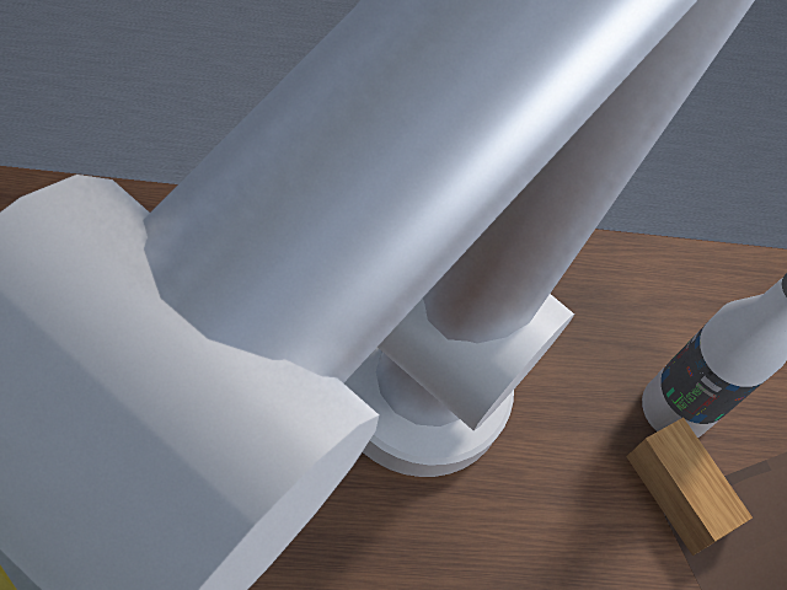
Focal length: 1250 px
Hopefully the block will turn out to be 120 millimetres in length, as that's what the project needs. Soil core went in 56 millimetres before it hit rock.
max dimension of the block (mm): 91
